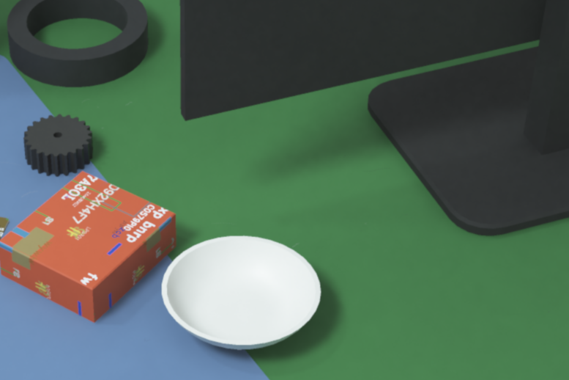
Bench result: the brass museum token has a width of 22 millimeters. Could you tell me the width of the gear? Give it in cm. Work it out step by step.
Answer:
Depth: about 107.0 cm
Edges: (24, 148), (92, 142)
Apparent span = sqrt((92 - 24)^2 + (148 - 142)^2) = 68 px
Focal length: about 1570 px
True span = depth * apparent span / focal length = 107.0 * 68 / 1570 = 4.6 cm
